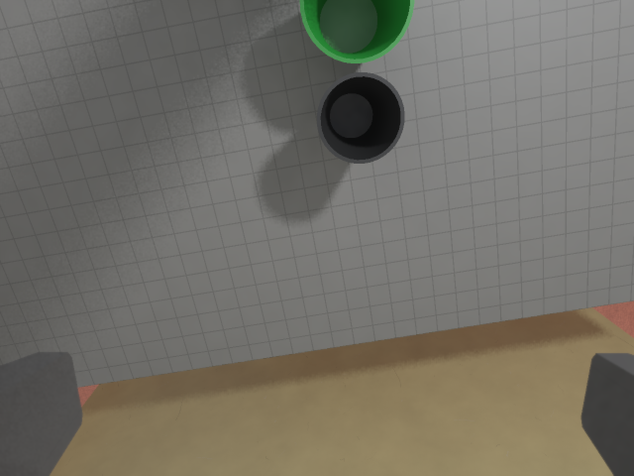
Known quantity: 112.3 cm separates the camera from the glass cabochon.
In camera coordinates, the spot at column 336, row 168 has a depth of 42.5 cm.
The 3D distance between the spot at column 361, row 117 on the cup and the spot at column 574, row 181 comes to 22.8 cm.
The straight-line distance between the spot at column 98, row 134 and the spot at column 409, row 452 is 52.3 cm.
